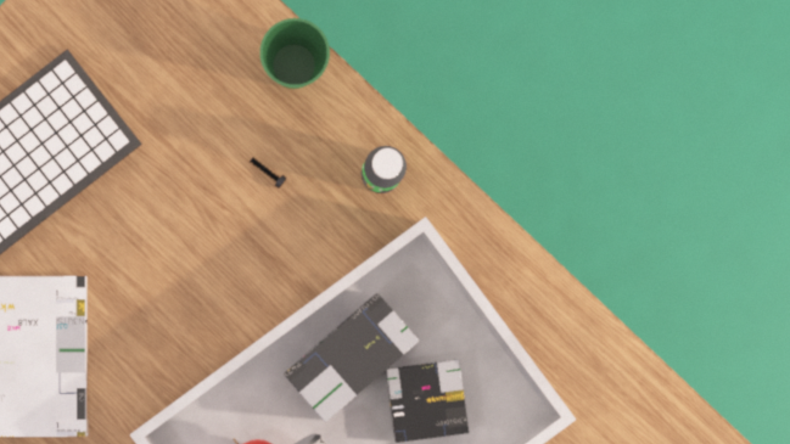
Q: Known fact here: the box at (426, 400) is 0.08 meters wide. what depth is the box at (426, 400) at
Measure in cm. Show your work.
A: Physical span ≈ 8.0 cm (as stated)
Edge pixels: (389, 406), (463, 396)
Apparent span = sqrt((463 - 389)^2 + (406 - 396)^2) = 75 px
Focal length ≈ 1940 px
Depth = focal length * physical span / apparent span = 1940 * 8.0 / 75 = 206.9 cm
